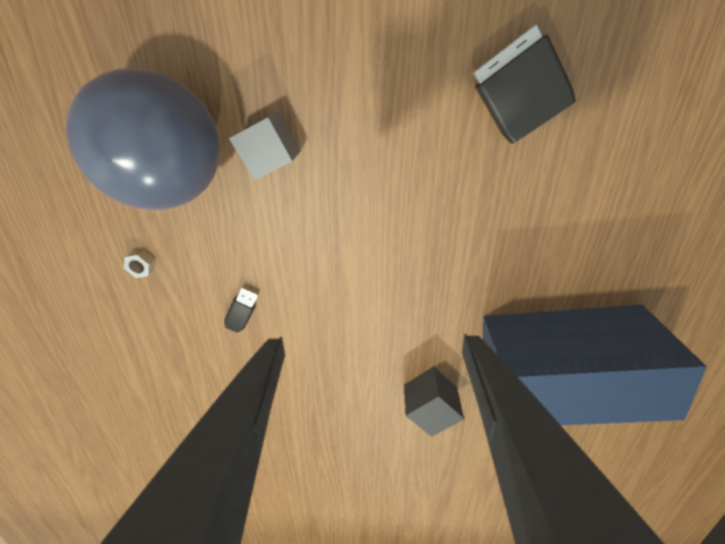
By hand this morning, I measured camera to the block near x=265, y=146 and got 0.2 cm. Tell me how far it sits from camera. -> It looks closer to 0.2 m, so I'd double-check that 0.2 cm.
